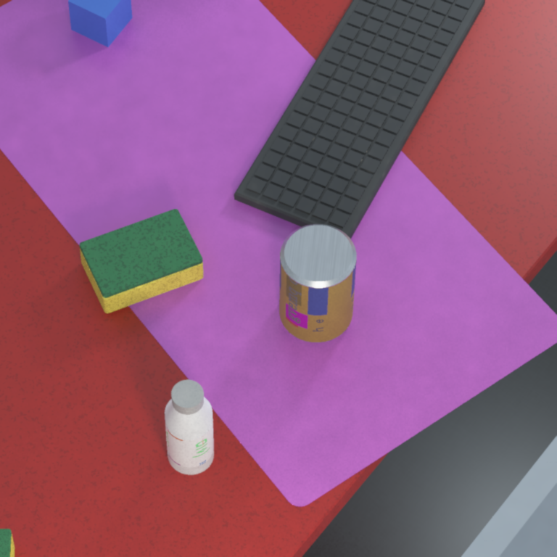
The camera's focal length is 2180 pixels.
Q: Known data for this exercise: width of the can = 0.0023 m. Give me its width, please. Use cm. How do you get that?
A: 0.0023 m can't be right, so I'll go by the picture.
Depth ~ 211.6 cm
Endpoints: (280, 282), (354, 284)
Apparent size = sqrt((354 - 280)**2 + (284 - 282)**2) = 74 px
Real size = depth * apparent size / focal length = 211.6 * 74 / 2180 = 7.2 cm
